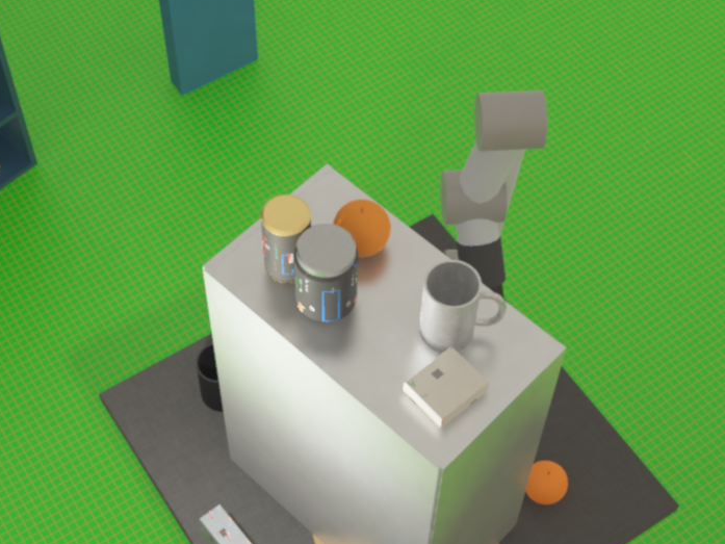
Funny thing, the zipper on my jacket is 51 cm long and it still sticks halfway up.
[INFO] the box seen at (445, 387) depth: 176 cm.
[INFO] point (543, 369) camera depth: 181 cm.
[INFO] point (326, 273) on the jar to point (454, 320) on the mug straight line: 17 cm.
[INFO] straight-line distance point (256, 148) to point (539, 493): 180 cm.
